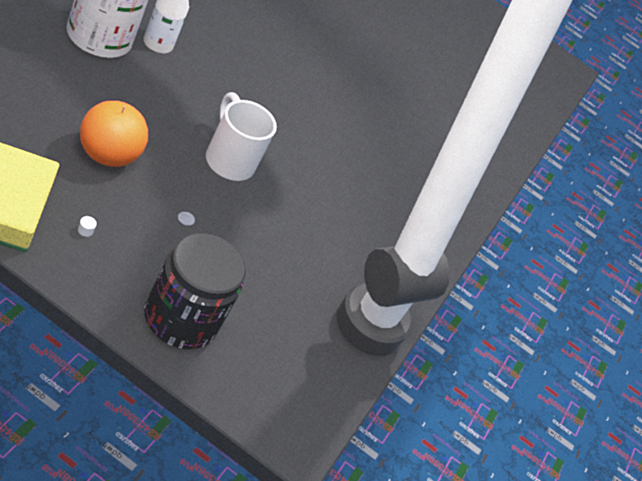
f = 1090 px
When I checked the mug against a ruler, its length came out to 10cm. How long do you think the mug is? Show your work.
Physical span = 10.0 cm (given)
Answer: 10.0 cm
